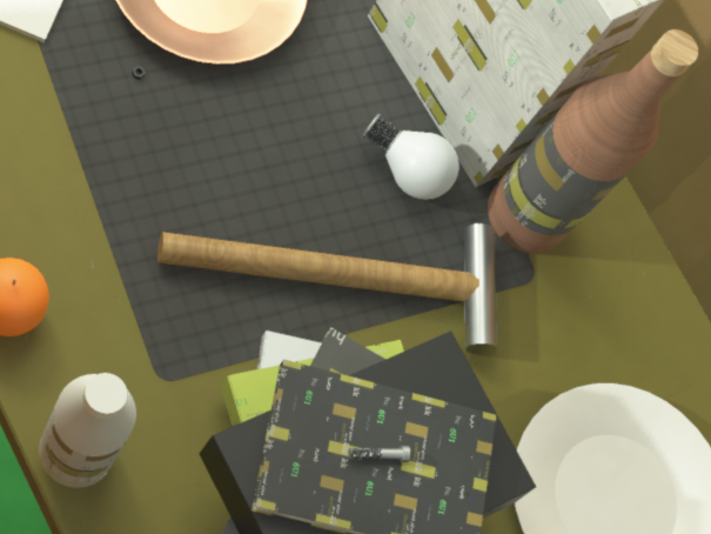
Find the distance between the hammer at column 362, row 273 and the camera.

1.49 m

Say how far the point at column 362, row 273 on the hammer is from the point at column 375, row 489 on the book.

0.23 m

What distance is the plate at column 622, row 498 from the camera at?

1.51 m

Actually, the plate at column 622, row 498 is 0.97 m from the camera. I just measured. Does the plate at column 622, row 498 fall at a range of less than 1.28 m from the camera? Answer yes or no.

yes

